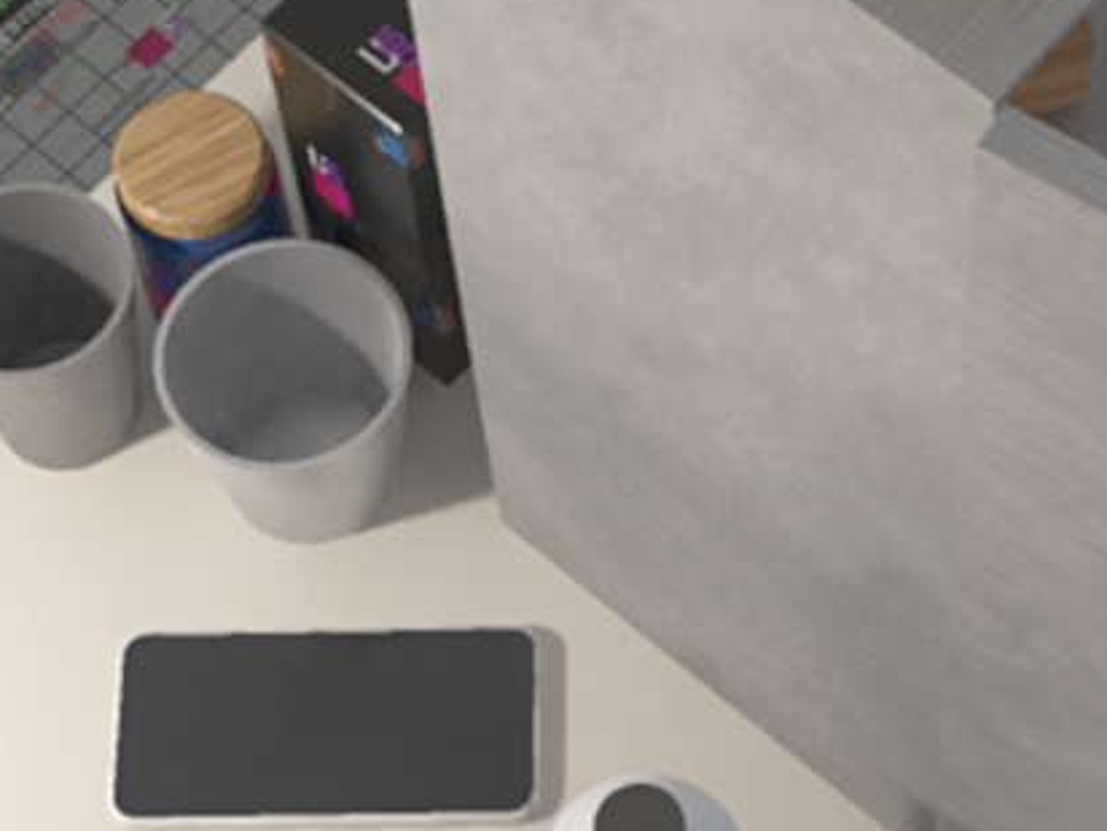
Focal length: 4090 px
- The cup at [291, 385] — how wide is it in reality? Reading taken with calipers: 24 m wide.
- Roughly 0.09 m. The 24 m figure must have the wrong number or unit.
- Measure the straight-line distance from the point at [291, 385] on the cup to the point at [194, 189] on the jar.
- It's about 0.1 m.
